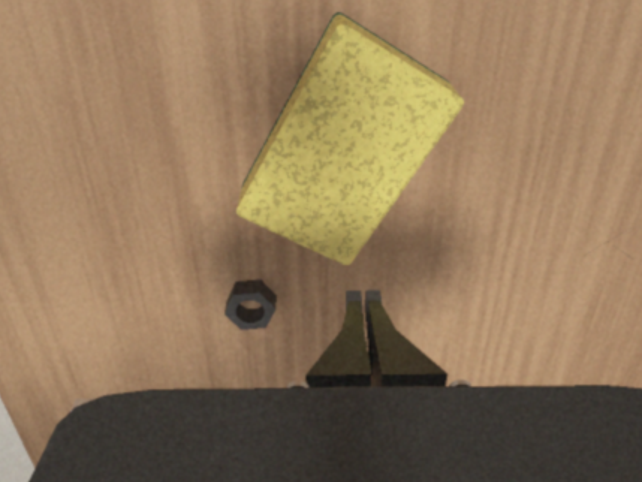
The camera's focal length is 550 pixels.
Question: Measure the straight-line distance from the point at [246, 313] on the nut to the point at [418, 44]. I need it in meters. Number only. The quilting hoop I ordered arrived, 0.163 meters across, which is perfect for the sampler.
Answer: 0.173

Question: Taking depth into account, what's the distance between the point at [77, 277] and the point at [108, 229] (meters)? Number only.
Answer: 0.039

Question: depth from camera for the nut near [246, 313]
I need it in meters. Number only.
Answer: 0.32

